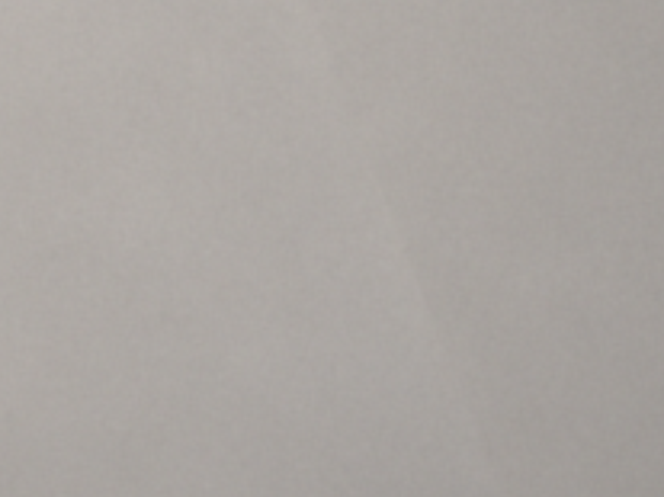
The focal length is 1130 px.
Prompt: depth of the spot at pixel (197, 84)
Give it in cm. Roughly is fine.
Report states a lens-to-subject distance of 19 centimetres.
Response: 19

